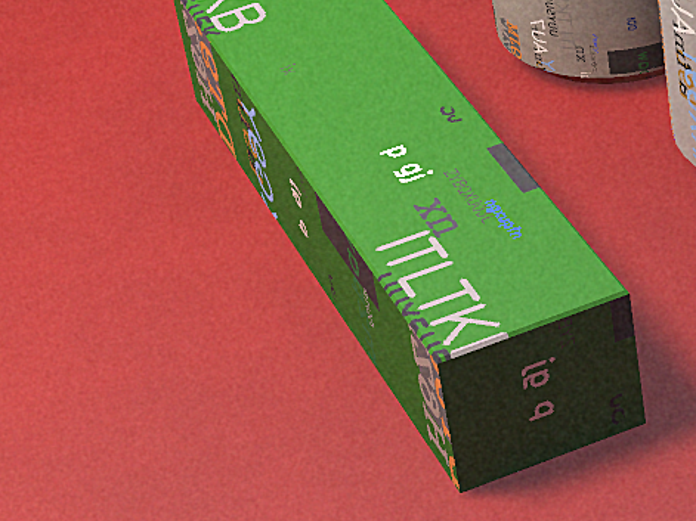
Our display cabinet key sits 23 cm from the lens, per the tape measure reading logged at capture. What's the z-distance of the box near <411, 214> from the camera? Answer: 66.7 cm
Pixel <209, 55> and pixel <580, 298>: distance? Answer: 16.6 cm
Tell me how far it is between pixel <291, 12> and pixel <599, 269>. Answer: 15 cm
